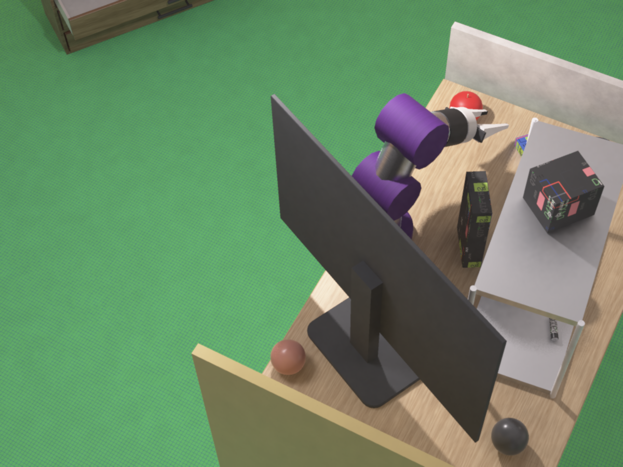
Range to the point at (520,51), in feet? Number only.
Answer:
7.4
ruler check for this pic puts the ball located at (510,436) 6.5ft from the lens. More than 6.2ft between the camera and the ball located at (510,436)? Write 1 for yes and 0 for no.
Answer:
1
